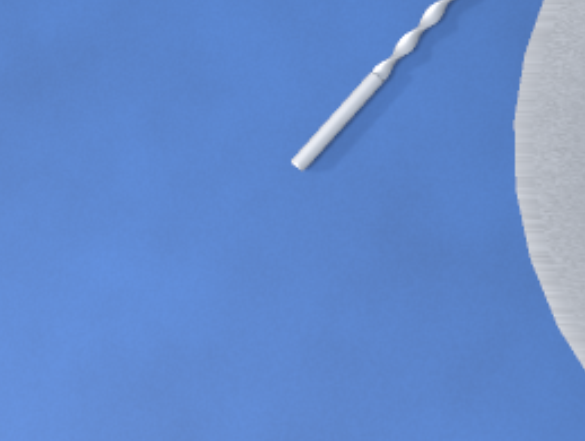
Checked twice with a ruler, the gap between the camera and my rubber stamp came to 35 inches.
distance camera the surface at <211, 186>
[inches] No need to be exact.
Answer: Around 9 inches
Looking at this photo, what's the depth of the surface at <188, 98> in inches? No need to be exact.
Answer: Around 9 inches
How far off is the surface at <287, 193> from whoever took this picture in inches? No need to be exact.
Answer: Around 9 inches
